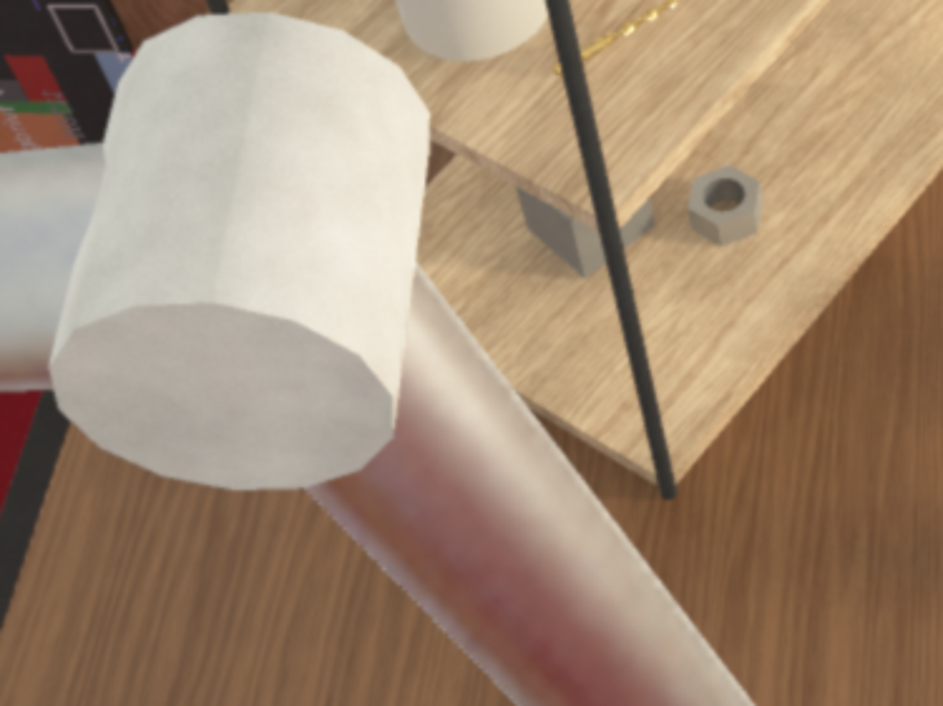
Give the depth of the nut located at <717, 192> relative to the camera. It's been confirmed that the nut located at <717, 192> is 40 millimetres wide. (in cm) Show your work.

Physical span ≈ 4.0 cm (your figure)
Endpoints: (690, 206), (760, 206)
Span in the image = 760 - 690 = 70 px
Focal length ≈ 2020 px
Distance from the camera = focal length * physical span / span in the image = 2020 * 4.0 / 70 = 115.4 cm
